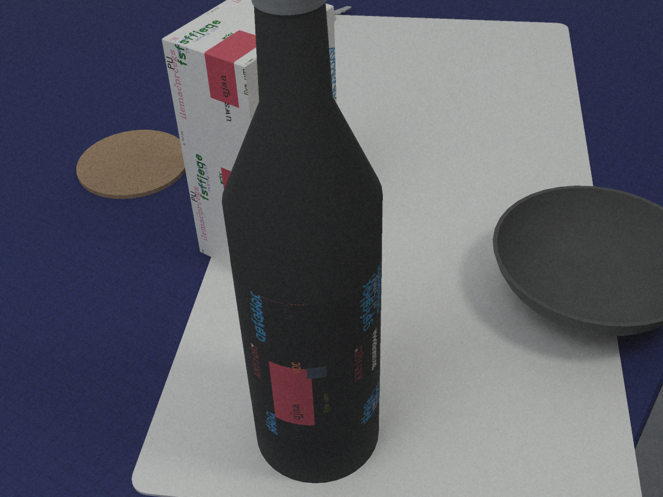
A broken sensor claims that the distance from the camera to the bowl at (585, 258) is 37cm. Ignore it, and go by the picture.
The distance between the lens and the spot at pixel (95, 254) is 65cm.
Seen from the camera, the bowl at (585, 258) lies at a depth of 62cm.
